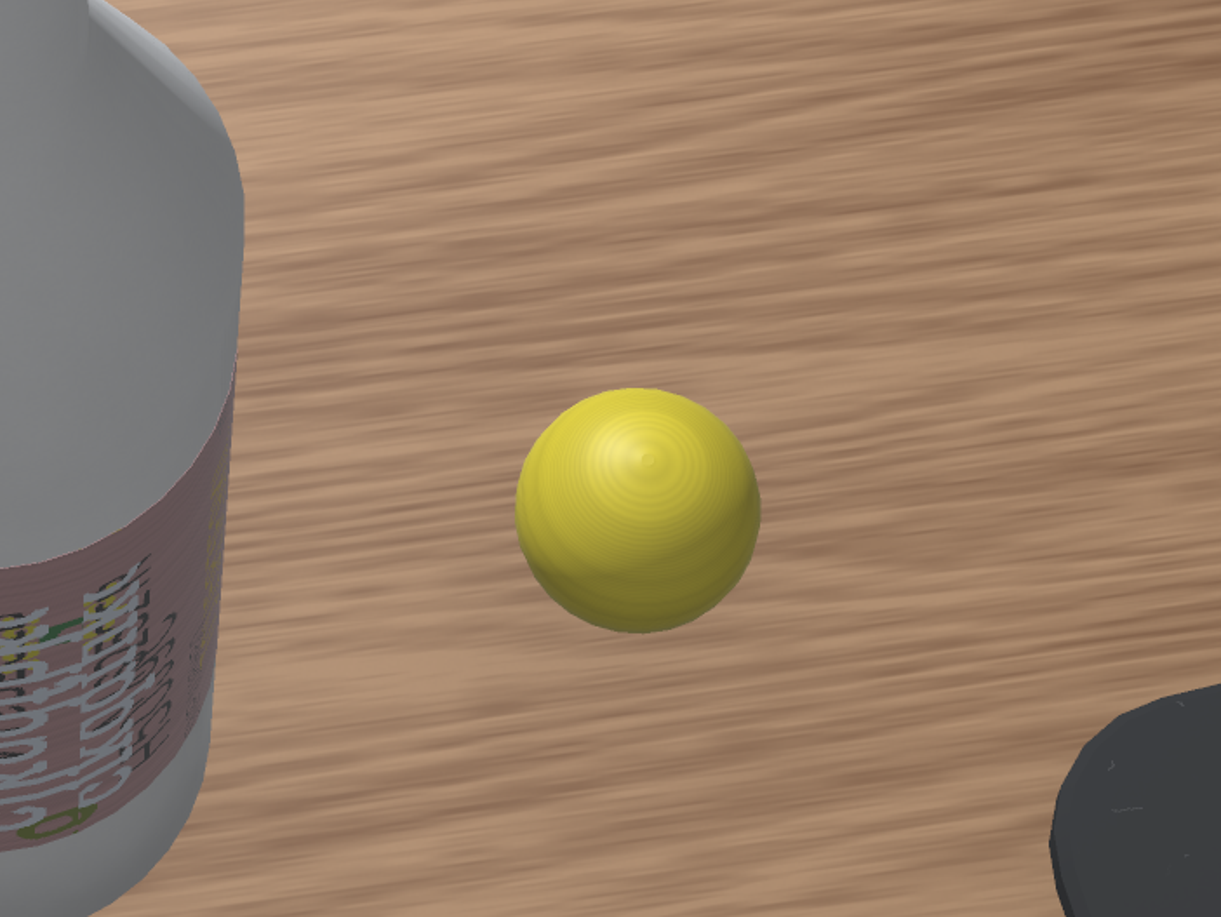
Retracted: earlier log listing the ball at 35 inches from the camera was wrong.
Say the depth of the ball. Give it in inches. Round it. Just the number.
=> 43
